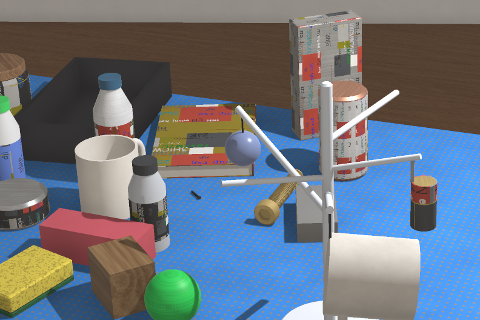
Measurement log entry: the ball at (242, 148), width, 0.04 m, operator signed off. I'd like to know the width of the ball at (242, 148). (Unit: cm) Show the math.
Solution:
Real span ≈ 4.0 cm, as given
There's nothing to calculate: the width is 4.0 cm.
